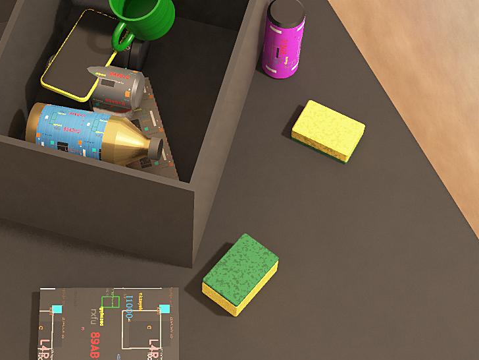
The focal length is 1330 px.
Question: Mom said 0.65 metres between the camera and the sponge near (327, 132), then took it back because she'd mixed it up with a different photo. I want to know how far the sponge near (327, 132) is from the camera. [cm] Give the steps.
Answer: Actual size: about 6.1 cm
Opposite edges: (318, 151), (336, 112)
Apparent size = sqrt((336 - 318)^2 + (151 - 112)^2) = 43 px
Depth = focal length * actual size / apparent size = 1330 * 6.1 / 43 = 188.7 cm
